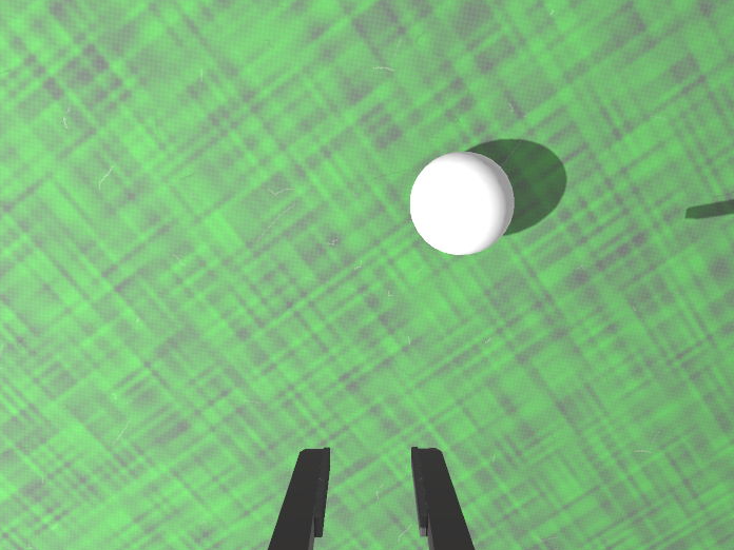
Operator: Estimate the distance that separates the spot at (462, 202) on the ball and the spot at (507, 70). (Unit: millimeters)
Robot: ~71 millimeters.
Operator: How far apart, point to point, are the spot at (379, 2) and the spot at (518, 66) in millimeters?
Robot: ~65 millimeters.
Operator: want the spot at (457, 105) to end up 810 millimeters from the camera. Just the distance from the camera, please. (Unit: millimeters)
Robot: ~242 millimeters.
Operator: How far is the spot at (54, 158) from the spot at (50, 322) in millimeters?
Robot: ~76 millimeters.
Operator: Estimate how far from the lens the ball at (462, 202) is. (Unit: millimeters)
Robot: ~211 millimeters.
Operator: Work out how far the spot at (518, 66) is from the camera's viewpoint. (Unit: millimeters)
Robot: ~239 millimeters.
